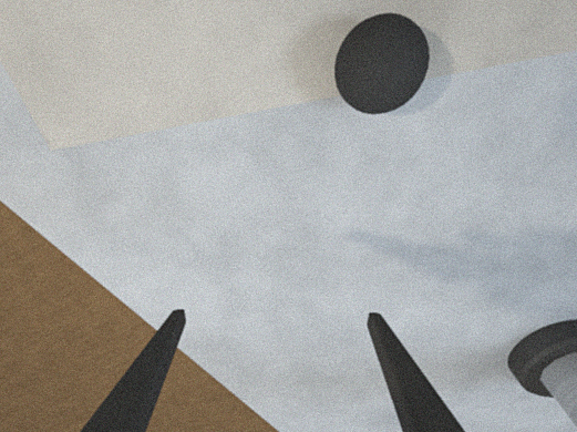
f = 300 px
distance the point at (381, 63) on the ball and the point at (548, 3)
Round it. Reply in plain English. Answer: 11 cm or so.
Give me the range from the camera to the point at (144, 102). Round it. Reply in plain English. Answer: Depth: 18 cm.
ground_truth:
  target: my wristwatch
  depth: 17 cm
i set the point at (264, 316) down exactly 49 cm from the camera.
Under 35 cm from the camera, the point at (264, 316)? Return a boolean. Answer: False
